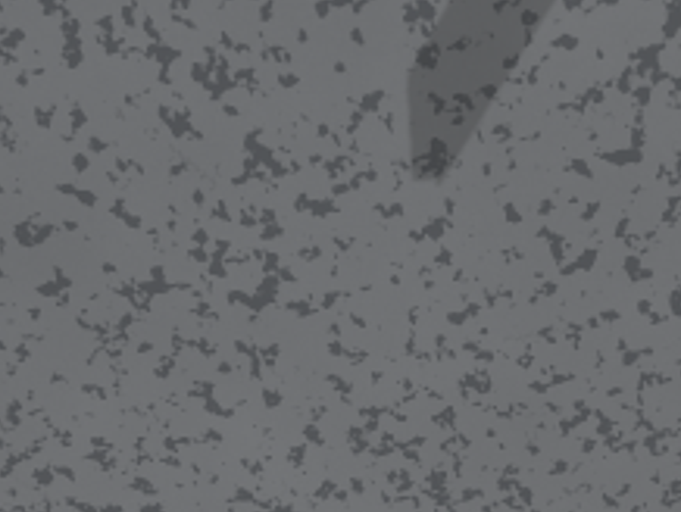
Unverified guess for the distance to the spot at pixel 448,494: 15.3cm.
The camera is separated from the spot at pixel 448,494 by 17.3cm.
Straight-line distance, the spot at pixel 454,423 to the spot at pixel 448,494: 1.6cm.
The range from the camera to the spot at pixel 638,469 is 16.7cm.
